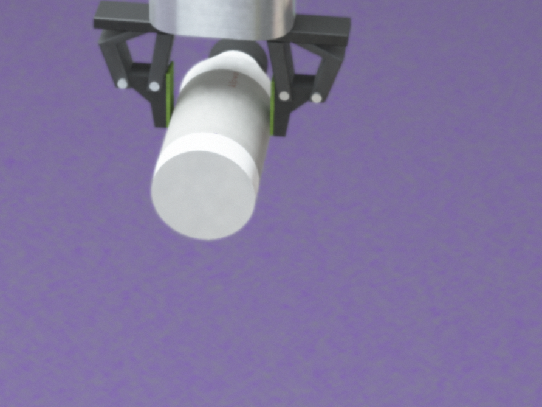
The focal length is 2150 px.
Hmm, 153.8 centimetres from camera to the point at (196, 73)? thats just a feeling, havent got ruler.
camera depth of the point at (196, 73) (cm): 101.7
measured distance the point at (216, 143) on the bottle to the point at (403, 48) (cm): 233.8
